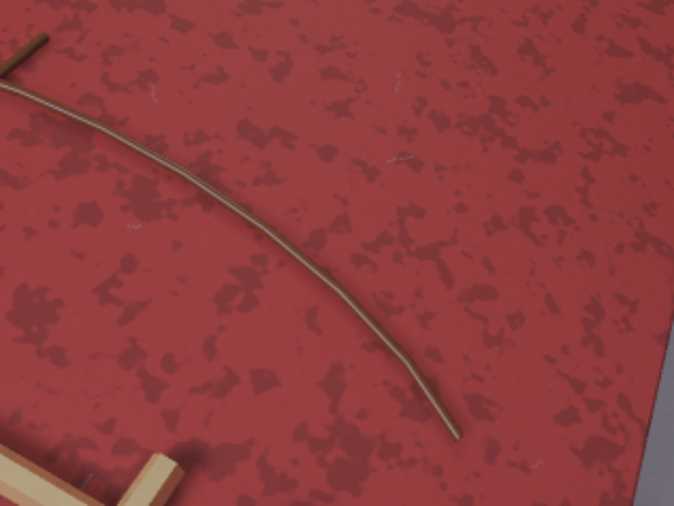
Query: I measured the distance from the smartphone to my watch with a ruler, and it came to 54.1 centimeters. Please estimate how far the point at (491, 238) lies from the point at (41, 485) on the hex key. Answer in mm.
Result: Just about 155 mm.
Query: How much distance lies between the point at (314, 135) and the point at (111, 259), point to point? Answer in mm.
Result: Roughly 82 mm in a straight line.
